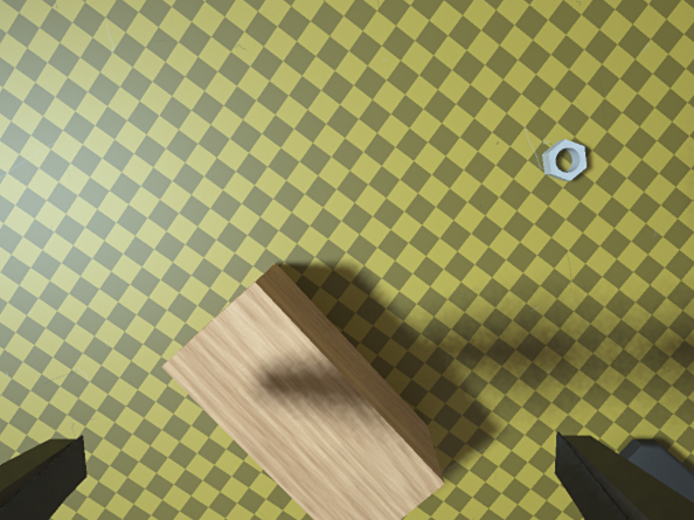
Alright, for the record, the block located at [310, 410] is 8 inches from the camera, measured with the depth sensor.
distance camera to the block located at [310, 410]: 8 inches
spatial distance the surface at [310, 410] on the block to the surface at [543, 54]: 7 inches
